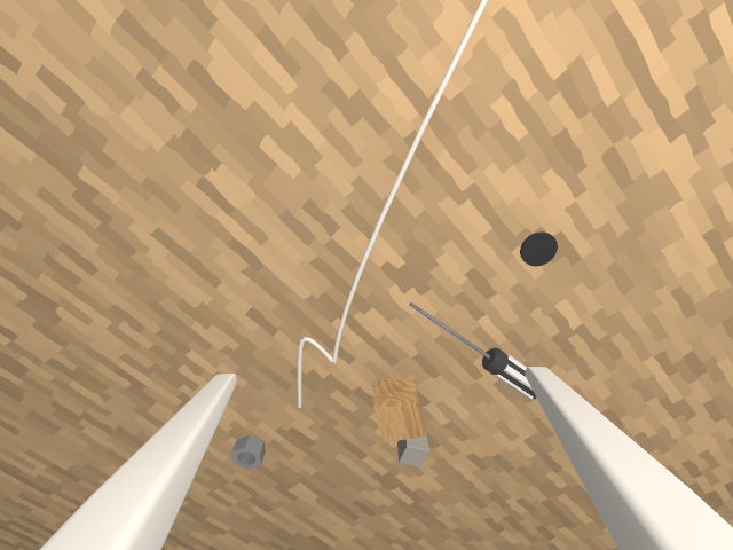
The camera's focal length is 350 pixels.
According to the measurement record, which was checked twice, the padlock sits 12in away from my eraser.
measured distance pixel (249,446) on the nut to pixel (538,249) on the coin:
11.5in.
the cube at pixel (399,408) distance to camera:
10.3in.
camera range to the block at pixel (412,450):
11.8in.
